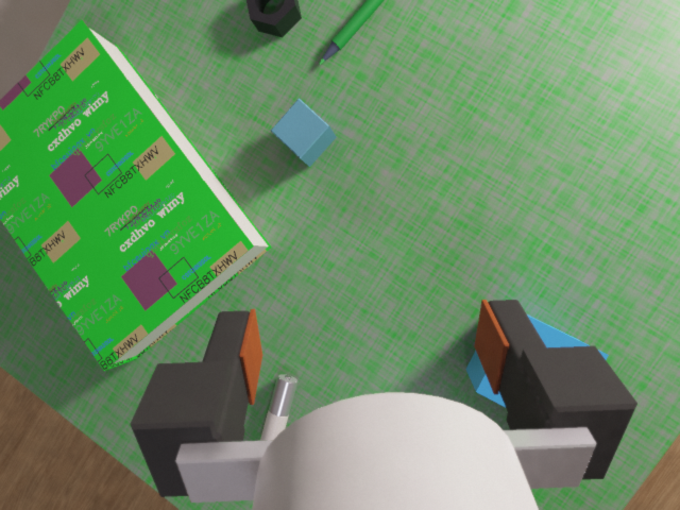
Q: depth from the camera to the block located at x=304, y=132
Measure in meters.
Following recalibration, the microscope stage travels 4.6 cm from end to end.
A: 0.281
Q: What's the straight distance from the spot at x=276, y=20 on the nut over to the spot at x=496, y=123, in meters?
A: 0.16
